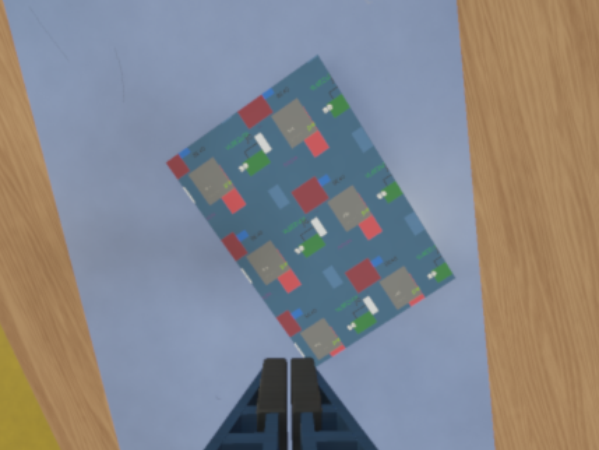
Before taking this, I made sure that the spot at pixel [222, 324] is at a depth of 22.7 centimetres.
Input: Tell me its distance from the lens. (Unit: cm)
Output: 22.7
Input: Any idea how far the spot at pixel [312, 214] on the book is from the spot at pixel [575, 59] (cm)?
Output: 20.5
